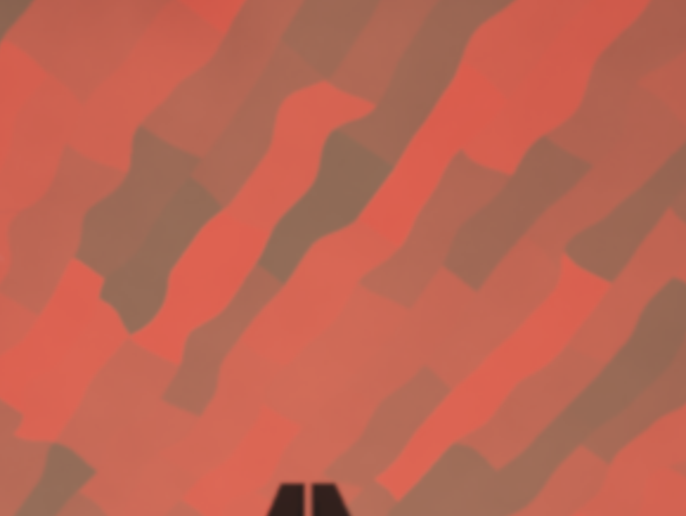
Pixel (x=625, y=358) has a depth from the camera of 21.6 centimetres.
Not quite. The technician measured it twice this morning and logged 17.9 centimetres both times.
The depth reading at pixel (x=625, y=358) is 17.9 centimetres.
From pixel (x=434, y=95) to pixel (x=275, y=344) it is 5.9 centimetres.
